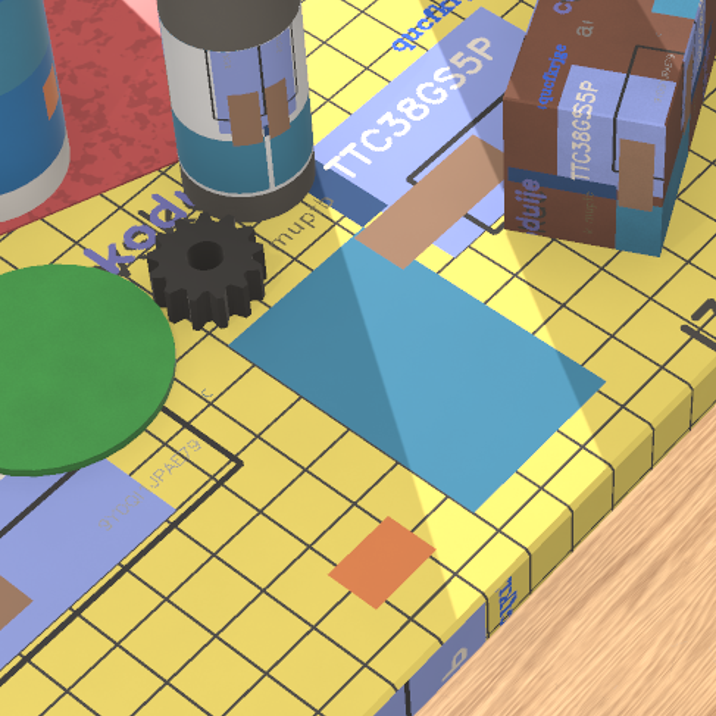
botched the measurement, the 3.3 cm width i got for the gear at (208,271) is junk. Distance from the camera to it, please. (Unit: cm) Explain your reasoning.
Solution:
Real span: about 4.3 cm
Edge pixels: (150, 277), (266, 264)
Span in the image = sqrt((266 - 150)^2 + (277 - 264)^2) = 117 px
Focal length: about 2750 px
Depth = focal length * real span / span in the image = 2750 * 4.3 / 117 = 101.1 cm
